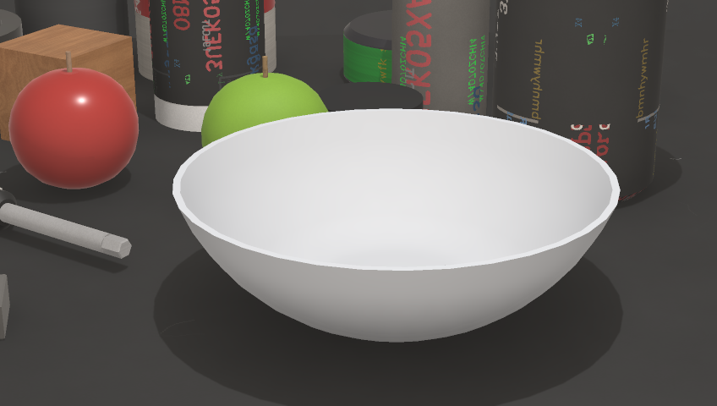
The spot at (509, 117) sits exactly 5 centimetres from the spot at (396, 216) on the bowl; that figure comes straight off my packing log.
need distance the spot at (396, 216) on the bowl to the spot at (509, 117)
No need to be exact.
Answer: In the real scene, the spot at (396, 216) on the bowl and the spot at (509, 117) are separated by 5 centimetres, point to point.
